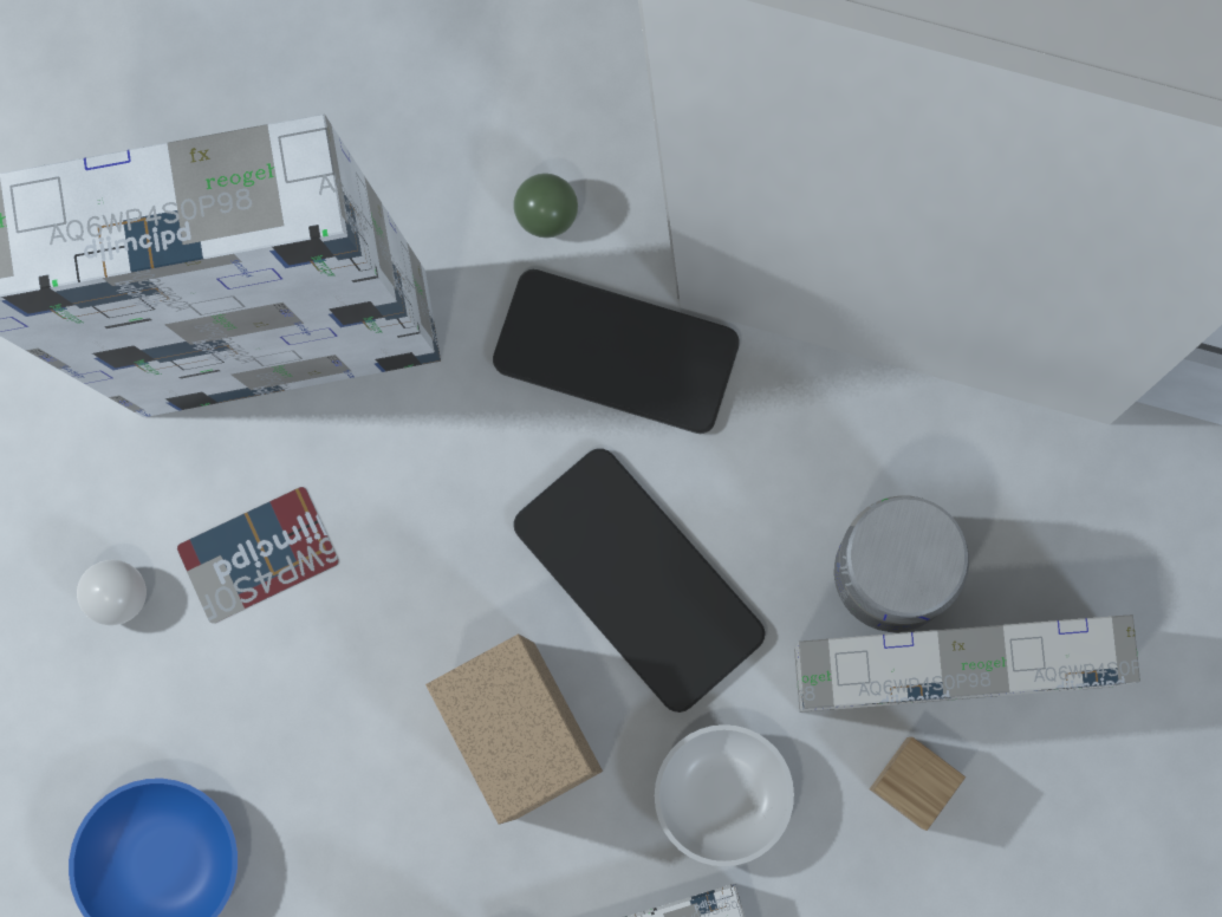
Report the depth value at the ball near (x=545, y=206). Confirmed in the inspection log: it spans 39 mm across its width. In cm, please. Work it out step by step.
Real size = 3.9 cm (as stated)
Opposite edges: (513, 206), (577, 206)
Size in the image = 577 - 513 = 64 px
Focal length ≈ 1860 px
Depth = focal length · real size / size in the image = 1860 · 3.9 / 64 = 113.3 cm
